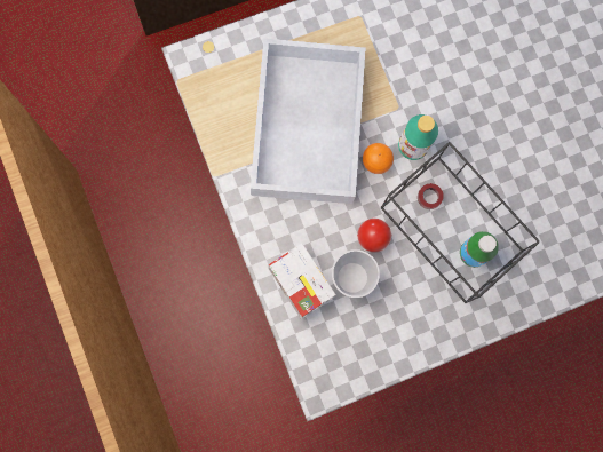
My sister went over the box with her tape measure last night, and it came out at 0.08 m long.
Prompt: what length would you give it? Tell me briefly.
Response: According to the information above, 0.08 m.

